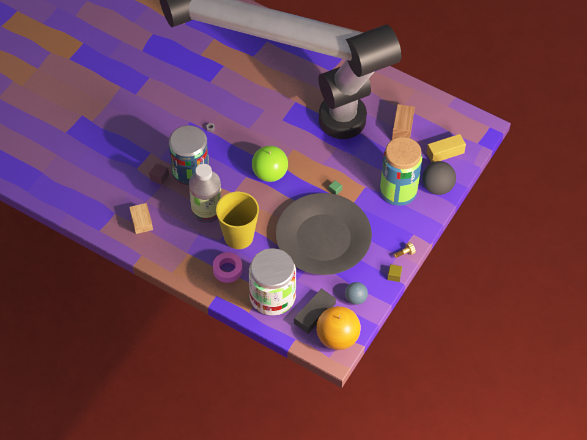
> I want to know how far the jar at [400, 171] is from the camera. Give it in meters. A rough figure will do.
2.7
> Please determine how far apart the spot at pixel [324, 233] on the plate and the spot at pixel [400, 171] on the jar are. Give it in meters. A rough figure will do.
0.2
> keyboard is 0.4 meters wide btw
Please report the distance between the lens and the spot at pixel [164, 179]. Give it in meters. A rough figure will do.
2.9
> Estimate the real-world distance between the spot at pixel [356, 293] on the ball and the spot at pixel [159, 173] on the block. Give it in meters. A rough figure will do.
0.5
